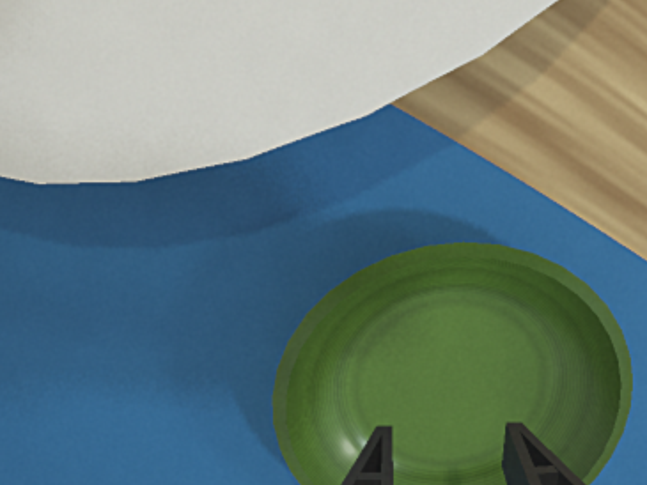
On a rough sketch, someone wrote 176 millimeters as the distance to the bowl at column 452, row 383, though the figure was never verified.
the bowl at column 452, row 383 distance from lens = 128 millimeters.
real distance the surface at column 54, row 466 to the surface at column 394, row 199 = 135 millimeters.
